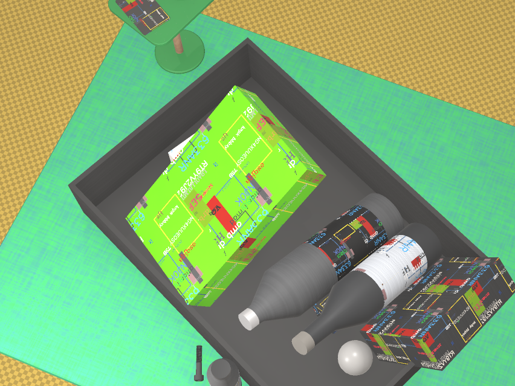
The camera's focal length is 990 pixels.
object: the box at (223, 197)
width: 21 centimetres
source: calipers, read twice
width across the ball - 6 centimetres
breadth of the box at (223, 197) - 21 centimetres
